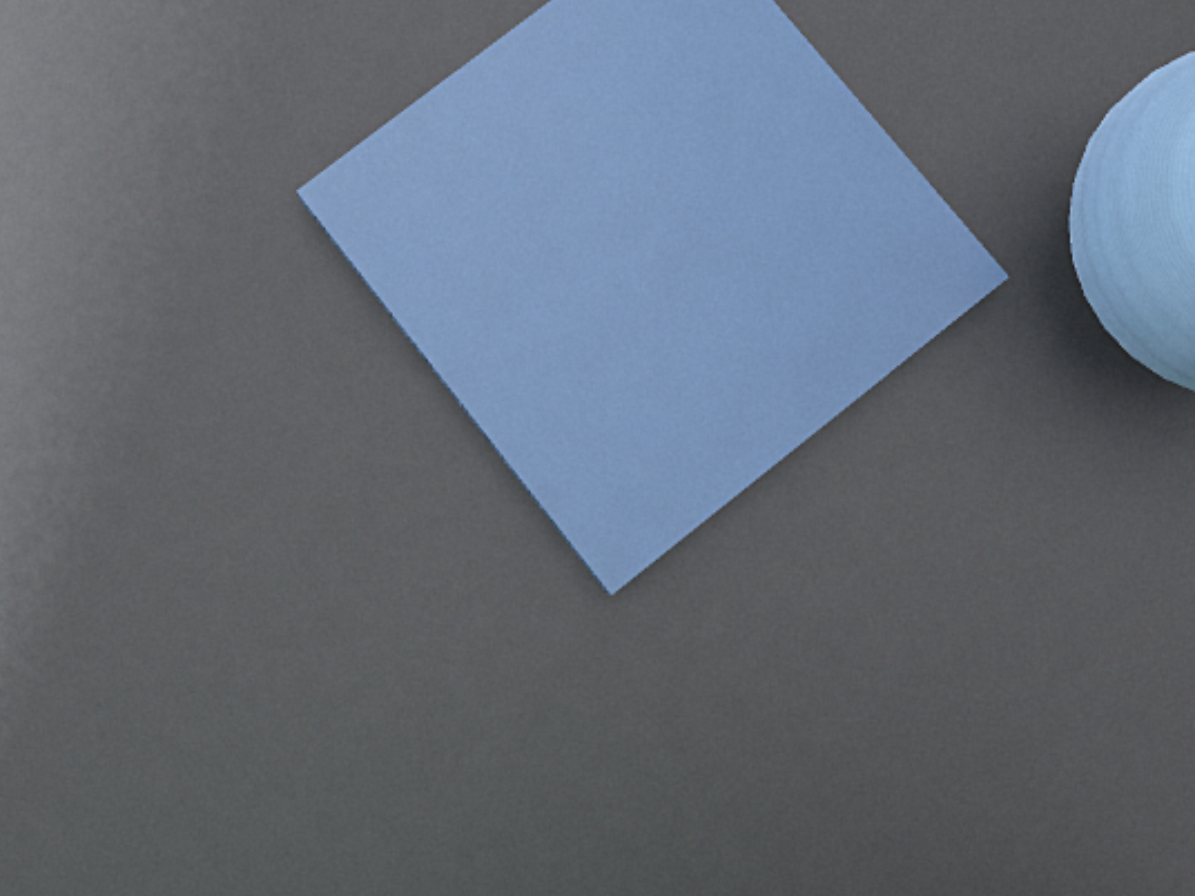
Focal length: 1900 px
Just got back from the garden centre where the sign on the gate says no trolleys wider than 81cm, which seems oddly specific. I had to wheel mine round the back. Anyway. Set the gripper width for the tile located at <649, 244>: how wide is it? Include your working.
Distance from the camera ≈ 20.2 cm
Edges: (453, 393), (845, 87)
Size in the image = √((845 - 453)² + (393 - 87)²) = 497 px
Actual size = distance from the camera · size in the image / focal length = 20.2 · 497 / 1900 = 5.3 cm
